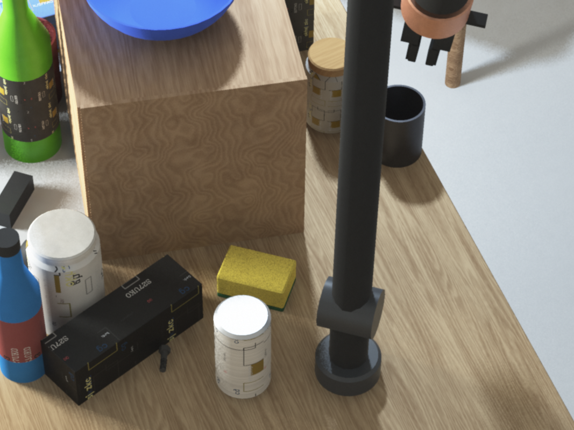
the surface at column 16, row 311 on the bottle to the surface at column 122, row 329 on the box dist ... 0.14m
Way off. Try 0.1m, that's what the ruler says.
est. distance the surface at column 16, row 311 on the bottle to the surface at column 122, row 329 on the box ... 0.1m
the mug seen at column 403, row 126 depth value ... 1.83m
